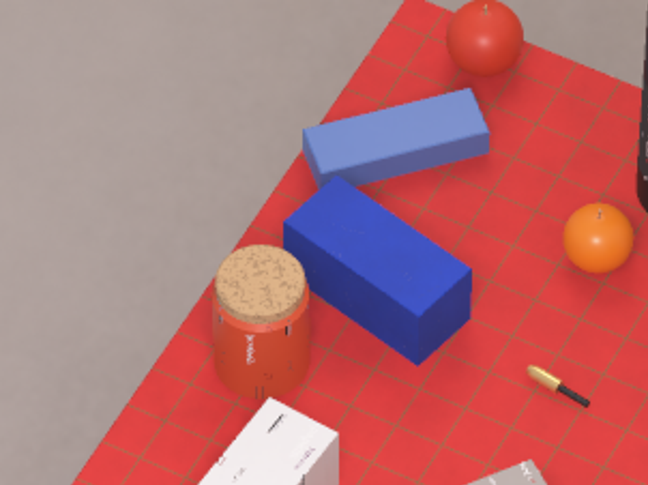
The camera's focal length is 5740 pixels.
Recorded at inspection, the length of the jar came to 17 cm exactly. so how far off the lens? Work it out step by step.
Real size = 17.0 cm (given)
Edges: (260, 245), (260, 398)
Apparent size = 398 − 245 = 153 px
Distance from the camera = focal length × real size / apparent size = 5740 × 17.0 / 153 = 637.8 cm
